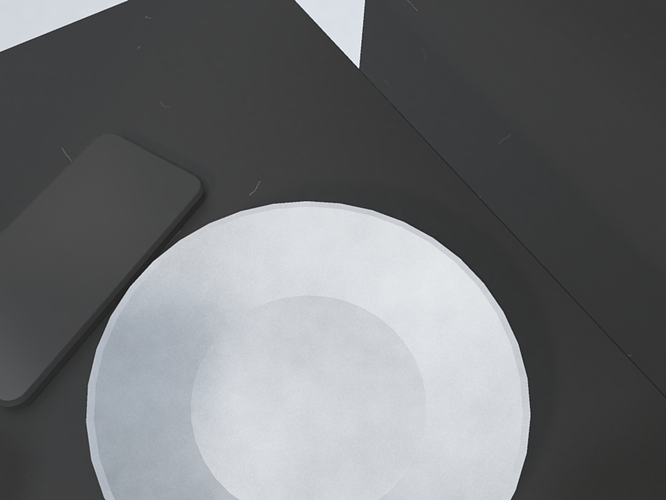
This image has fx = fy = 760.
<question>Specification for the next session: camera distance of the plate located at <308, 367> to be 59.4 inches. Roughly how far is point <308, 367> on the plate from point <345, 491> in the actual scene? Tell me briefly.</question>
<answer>The Euclidean distance from point <308, 367> on the plate to point <345, 491> measures 2.2 inches.</answer>
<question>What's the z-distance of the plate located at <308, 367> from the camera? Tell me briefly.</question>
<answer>Seen from the camera, the plate located at <308, 367> lies at a depth of 13.1 inches.</answer>
